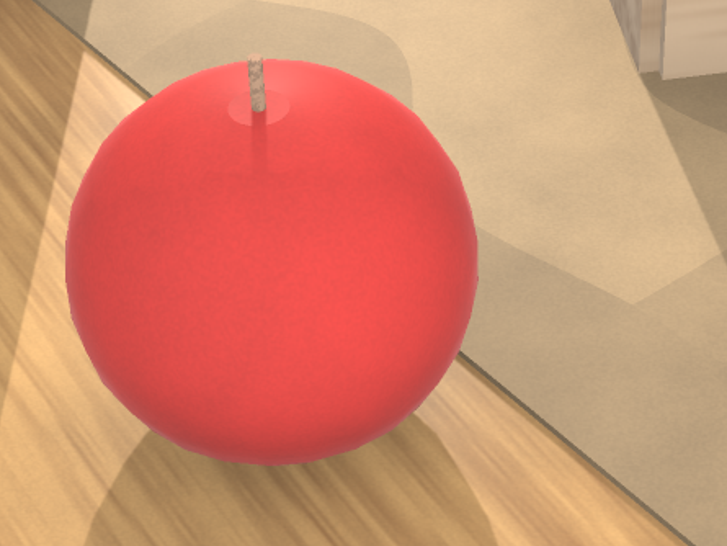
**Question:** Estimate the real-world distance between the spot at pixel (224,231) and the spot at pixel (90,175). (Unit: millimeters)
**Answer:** 35 millimeters

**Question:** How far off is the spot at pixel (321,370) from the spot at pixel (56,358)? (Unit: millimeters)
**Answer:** 83 millimeters

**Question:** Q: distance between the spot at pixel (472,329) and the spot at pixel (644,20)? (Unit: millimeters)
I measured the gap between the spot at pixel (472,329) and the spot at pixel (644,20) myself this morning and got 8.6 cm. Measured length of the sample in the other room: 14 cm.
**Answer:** 86 millimeters

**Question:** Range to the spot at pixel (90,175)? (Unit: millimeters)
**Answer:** 391 millimeters

